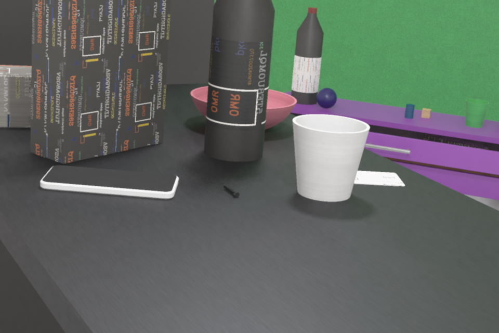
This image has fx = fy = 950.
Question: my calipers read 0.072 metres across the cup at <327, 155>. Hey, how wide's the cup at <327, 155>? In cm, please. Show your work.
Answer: Actual size = 7.2 cm (given)
No estimate is needed, so the answer is 7.2 cm.
